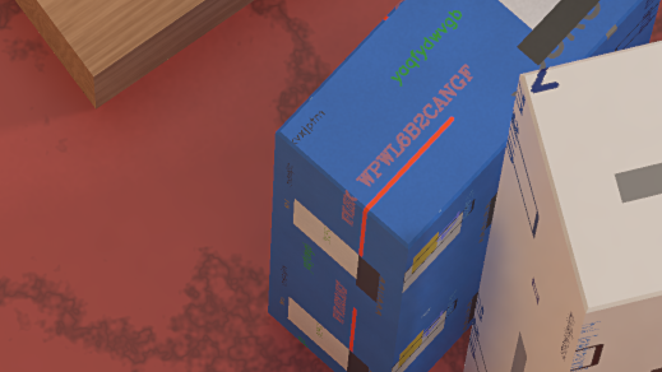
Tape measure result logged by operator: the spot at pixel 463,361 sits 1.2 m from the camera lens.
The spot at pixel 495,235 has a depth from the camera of 1.07 m.
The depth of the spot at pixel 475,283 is 1.16 m.
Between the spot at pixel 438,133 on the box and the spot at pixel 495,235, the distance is 0.02 m.
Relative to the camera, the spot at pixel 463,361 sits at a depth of 1.2 m.
